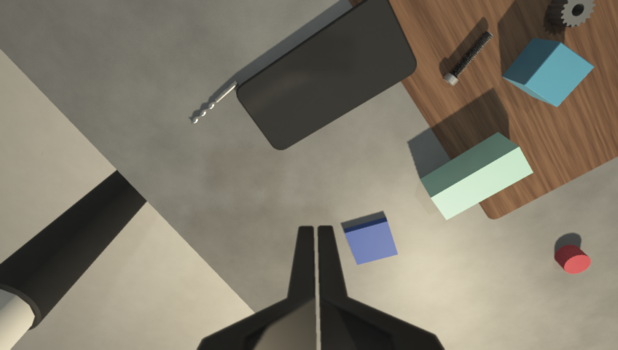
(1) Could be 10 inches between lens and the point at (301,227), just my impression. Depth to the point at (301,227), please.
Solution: 3.9 inches
